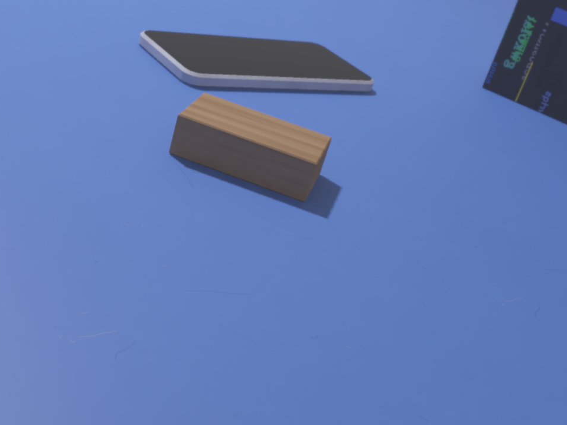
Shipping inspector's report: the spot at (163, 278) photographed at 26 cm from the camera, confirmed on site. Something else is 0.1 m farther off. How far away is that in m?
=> 0.36 m.
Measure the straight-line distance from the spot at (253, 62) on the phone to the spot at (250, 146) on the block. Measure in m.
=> Approximately 0.133 m.
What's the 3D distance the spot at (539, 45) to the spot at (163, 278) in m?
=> Approximately 0.363 m.
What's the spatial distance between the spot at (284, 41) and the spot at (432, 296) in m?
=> Approximately 0.251 m.
